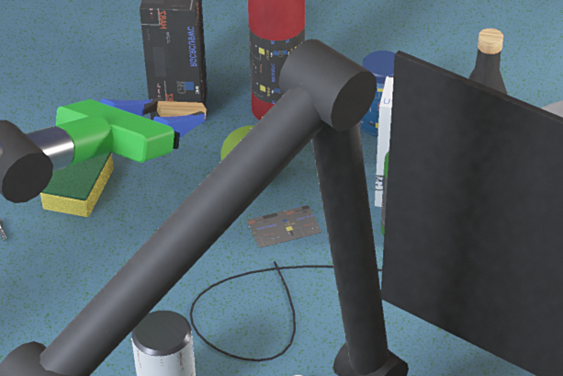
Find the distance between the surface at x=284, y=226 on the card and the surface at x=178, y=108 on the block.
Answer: 0.26 m.
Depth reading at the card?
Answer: 1.83 m.
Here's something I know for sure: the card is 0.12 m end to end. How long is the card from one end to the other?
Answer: 0.12 m.
